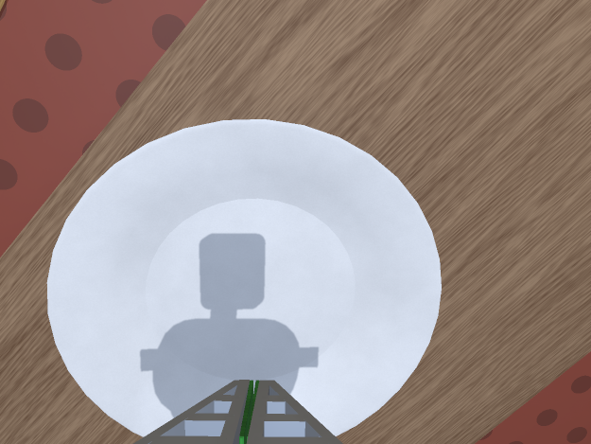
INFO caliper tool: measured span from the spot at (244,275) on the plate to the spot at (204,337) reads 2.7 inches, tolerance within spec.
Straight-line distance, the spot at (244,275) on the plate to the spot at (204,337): 2.7 inches.
